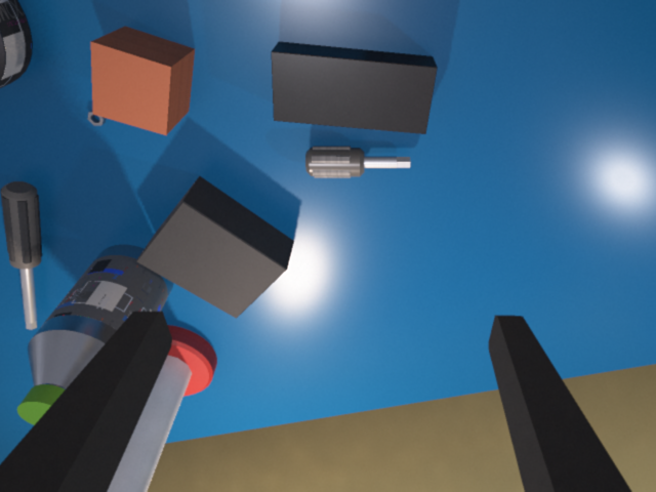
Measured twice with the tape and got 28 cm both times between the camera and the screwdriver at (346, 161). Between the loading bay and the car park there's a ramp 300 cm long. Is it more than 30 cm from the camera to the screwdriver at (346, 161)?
no

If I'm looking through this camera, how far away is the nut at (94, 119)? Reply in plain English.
29.7 cm.

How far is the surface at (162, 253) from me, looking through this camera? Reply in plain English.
That's 31.4 cm.

